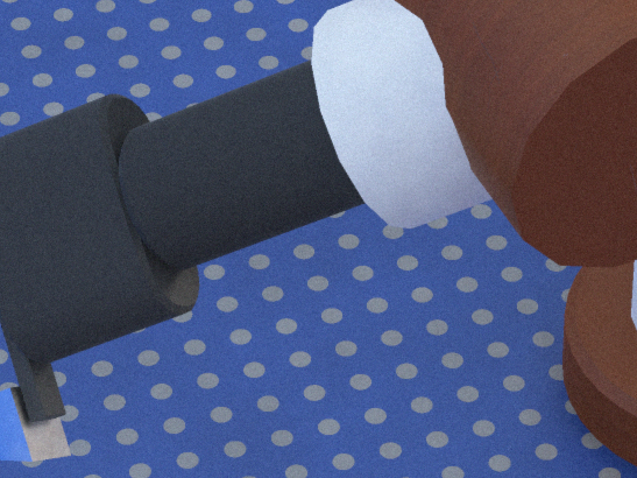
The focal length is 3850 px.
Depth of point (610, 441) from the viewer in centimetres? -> 146.6 centimeters
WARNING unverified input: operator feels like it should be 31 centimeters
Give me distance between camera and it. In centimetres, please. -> 146.6 centimeters
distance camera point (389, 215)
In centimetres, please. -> 117.2 centimeters
